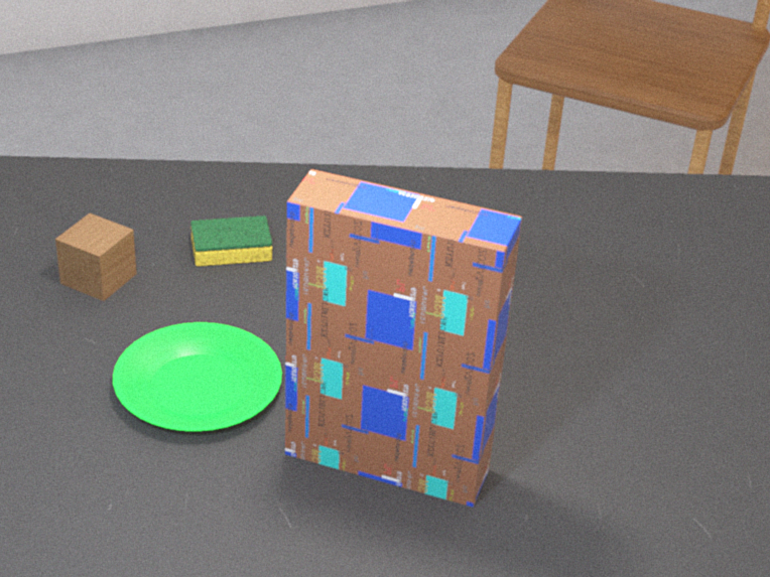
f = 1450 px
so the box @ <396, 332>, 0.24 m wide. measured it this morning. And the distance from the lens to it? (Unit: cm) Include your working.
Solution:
Real size ≈ 24.0 cm (given)
Edges: (286, 324), (504, 352)
Size in the image = √((504 − 286)² + (352 − 324)²) = 220 px
Depth = focal length × real size / size in the image = 1450 × 24.0 / 220 = 158.2 cm
